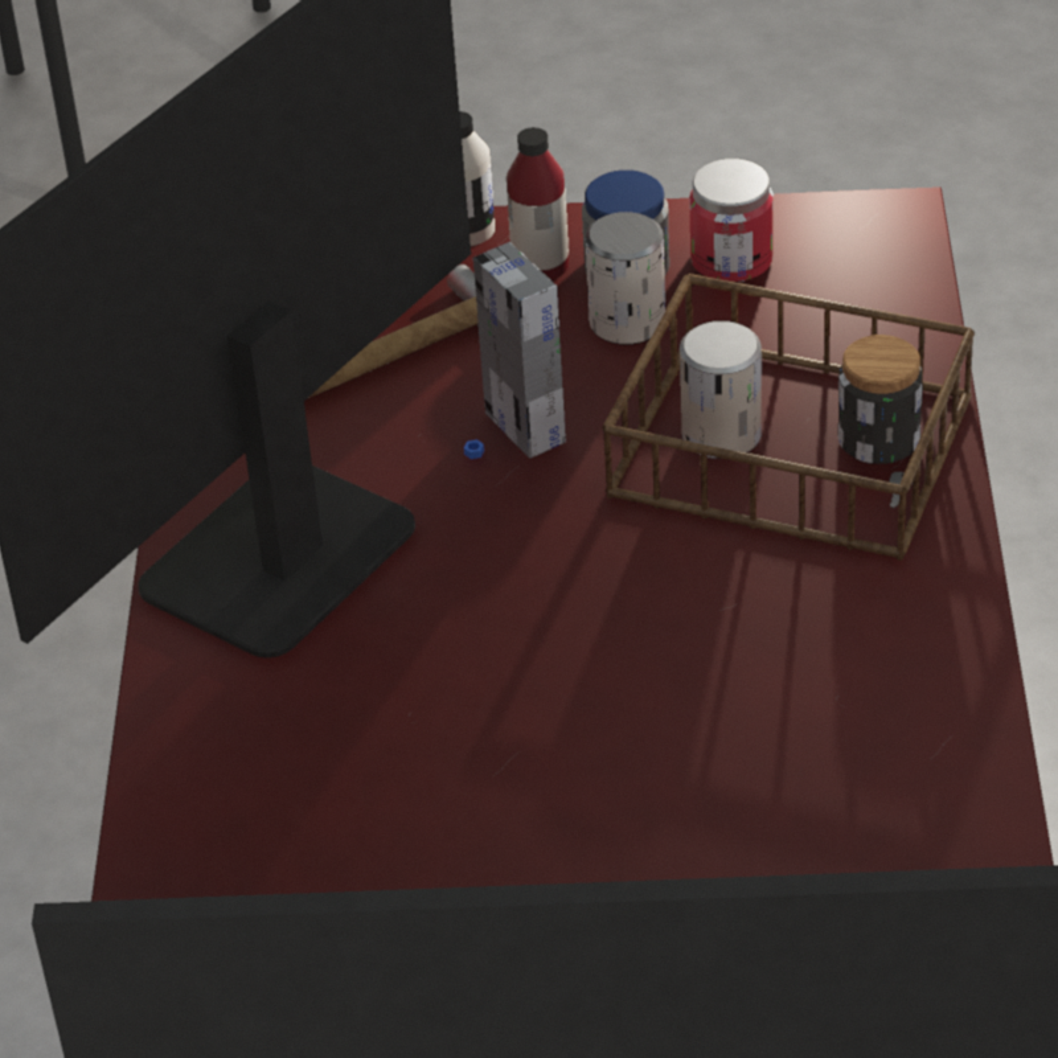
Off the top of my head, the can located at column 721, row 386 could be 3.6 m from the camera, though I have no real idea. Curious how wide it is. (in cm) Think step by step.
Depth ≈ 284.7 cm
Endpoints: (681, 386), (761, 386)
Span in pixels = 761 - 681 = 80 px
Focal length ≈ 3130 px
Physical span = depth · span in pixels / focal length = 284.7 · 80 / 3130 = 7.3 cm
